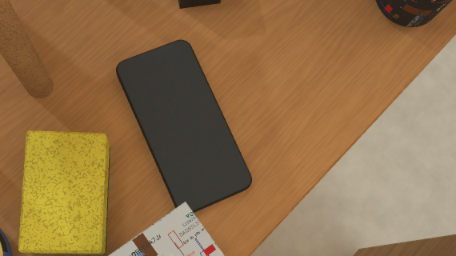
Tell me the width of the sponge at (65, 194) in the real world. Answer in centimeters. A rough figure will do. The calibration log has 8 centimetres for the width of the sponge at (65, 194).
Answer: 8 centimetres
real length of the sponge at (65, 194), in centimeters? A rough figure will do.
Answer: 12 centimetres
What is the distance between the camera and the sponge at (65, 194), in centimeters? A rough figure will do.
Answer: 49 centimetres
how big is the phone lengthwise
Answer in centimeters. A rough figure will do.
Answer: 18 centimetres
